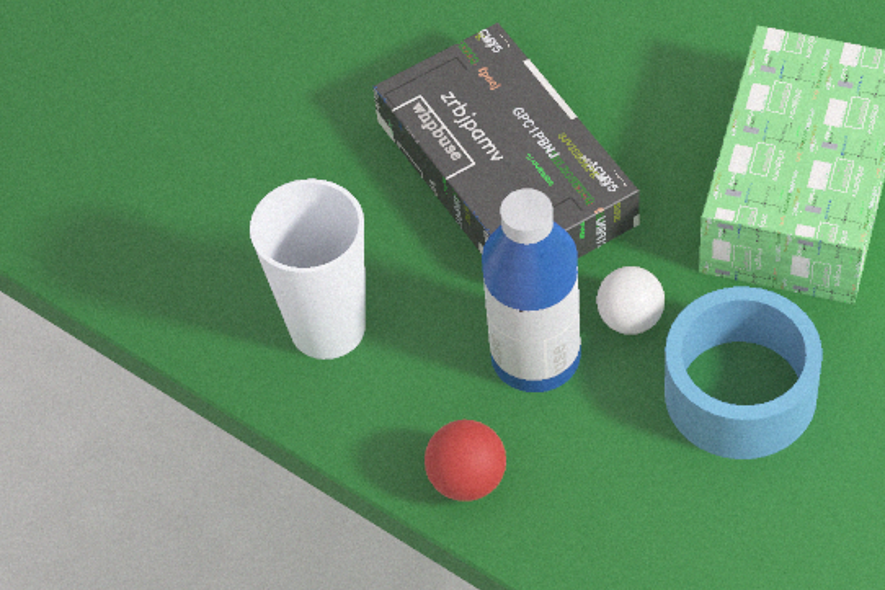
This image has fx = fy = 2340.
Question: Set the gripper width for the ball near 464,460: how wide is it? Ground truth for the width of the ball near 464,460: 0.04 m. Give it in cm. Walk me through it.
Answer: Physical size = 4.0 cm (given)
There's nothing to calculate: the width is 4.0 cm.
